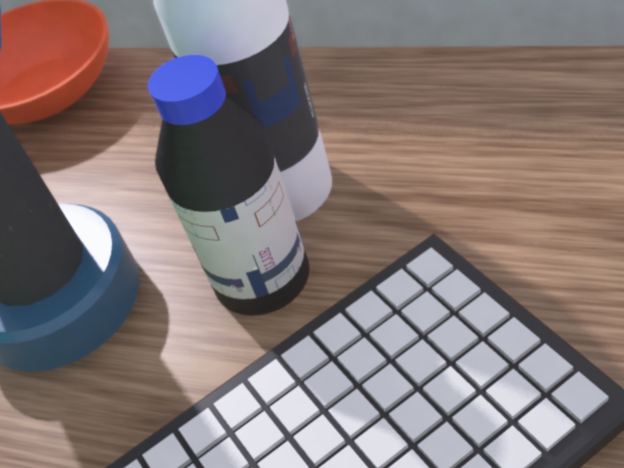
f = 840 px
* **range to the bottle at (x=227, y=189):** 363 millimetres
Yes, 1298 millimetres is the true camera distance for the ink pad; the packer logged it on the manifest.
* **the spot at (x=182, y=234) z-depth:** 480 millimetres
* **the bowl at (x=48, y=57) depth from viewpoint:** 619 millimetres
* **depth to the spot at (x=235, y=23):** 370 millimetres
